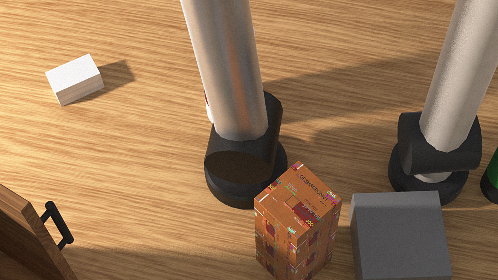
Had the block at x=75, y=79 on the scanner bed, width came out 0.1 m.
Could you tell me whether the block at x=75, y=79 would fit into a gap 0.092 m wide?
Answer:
No.
